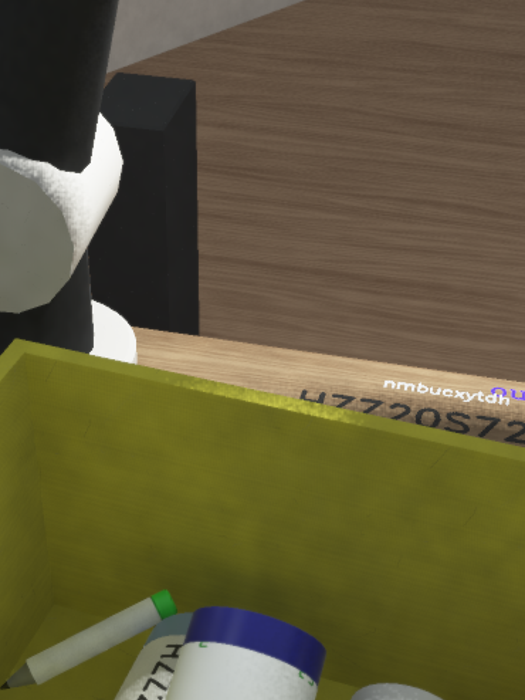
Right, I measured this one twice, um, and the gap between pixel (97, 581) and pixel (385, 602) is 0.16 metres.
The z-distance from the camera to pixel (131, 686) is 0.57 metres.
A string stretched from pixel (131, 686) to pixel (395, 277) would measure 2.184 metres.
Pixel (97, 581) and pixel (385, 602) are 0.16 metres apart.
